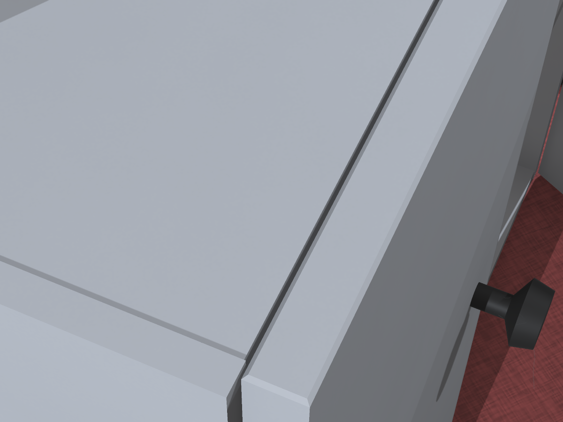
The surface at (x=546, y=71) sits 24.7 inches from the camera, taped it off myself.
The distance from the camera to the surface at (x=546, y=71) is 24.7 inches.
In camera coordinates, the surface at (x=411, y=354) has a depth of 12.7 inches.
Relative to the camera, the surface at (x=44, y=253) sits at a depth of 8.8 inches.
